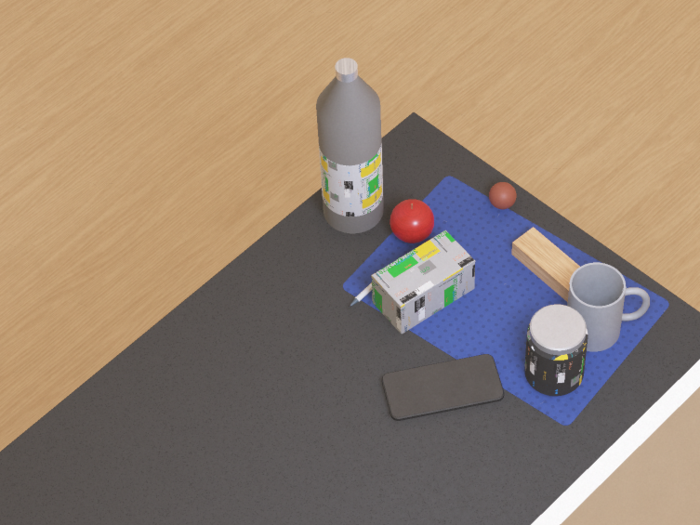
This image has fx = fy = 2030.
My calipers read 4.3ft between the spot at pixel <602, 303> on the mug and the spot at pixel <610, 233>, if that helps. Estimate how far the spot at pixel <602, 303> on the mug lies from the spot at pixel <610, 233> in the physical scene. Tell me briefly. It comes to 4.3ft.
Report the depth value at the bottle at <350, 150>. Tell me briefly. It's 10.5ft away.
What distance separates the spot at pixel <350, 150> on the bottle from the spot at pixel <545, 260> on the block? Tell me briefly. I get 1.2ft.
